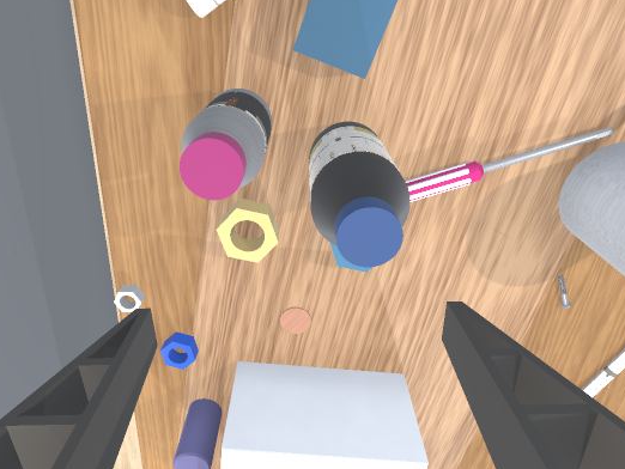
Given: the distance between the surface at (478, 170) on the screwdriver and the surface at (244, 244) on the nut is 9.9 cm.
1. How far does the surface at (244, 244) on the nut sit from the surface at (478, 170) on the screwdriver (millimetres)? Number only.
99
